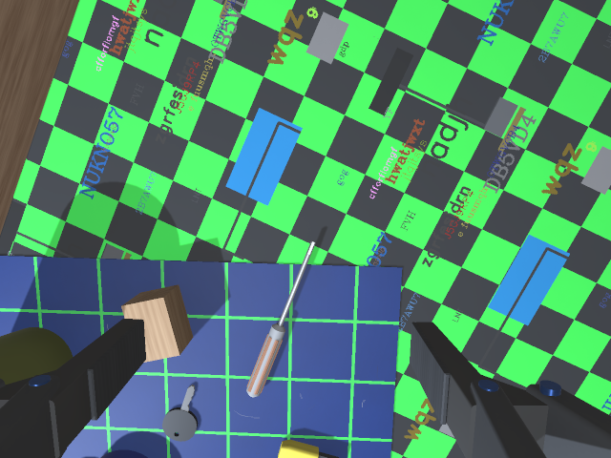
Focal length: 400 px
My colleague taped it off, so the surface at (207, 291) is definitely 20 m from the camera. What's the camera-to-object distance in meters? 20 m can't be right. It looks like about 0.307 m.
